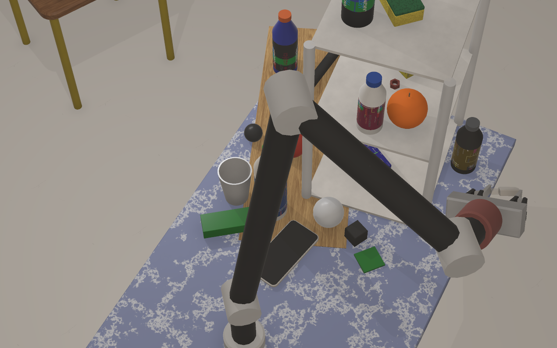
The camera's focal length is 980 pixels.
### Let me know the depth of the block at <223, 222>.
about 2.1 m

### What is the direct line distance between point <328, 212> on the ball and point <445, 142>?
about 0.36 m

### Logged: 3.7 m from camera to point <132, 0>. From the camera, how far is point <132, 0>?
3.7 m

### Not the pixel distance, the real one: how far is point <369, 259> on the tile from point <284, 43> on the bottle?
about 0.56 m

